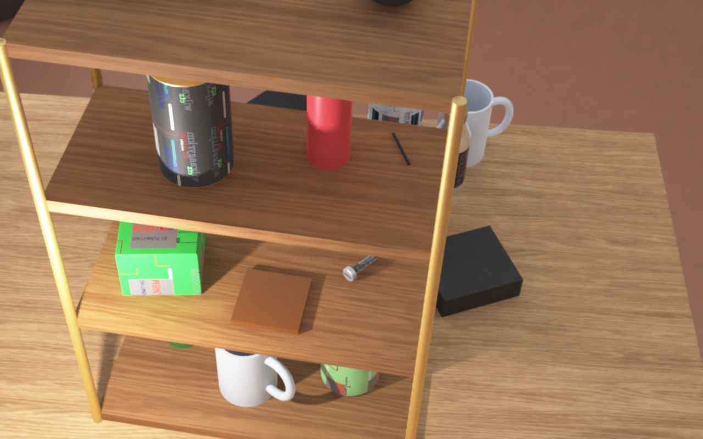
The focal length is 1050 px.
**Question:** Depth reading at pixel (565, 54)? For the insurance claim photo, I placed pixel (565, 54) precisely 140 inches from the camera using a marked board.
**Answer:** 140 inches

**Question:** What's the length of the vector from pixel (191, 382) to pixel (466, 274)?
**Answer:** around 18.4 inches

